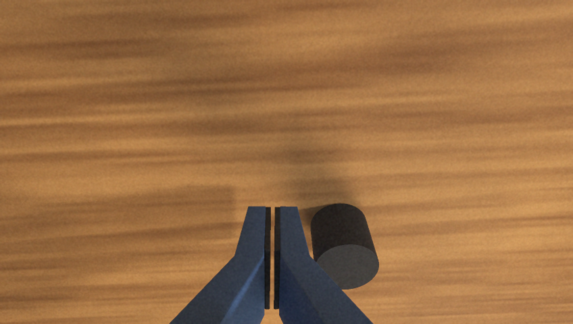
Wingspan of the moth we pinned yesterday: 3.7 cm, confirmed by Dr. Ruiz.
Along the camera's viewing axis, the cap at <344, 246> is 10 cm out.
